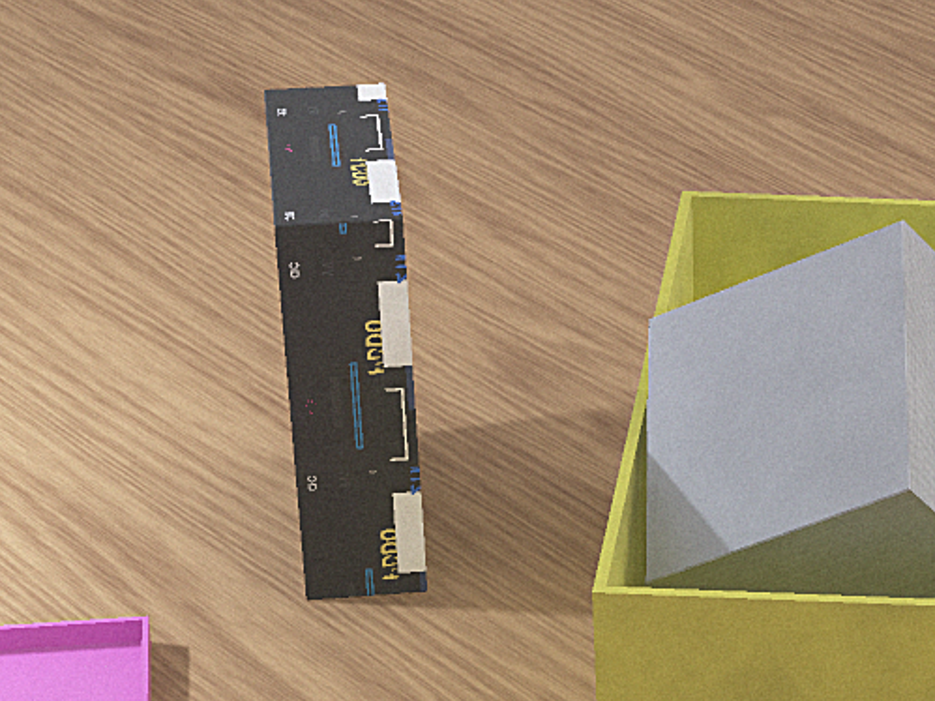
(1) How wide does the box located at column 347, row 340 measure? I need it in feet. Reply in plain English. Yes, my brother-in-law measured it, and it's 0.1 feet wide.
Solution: Measured across, the box located at column 347, row 340 comes to 0.1 feet.
